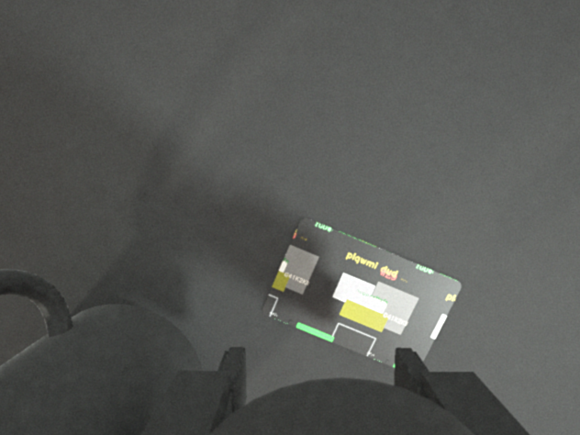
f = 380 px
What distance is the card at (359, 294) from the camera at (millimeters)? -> The depth is 190mm.
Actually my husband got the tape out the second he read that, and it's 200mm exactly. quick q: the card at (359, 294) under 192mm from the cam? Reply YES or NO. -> NO.
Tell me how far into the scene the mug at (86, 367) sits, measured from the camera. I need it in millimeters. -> 149mm.
